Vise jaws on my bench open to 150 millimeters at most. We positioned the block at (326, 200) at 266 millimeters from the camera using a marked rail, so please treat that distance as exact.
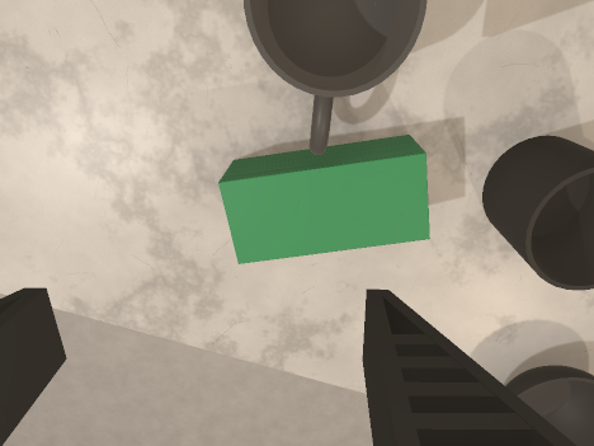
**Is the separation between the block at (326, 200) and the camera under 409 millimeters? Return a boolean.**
true

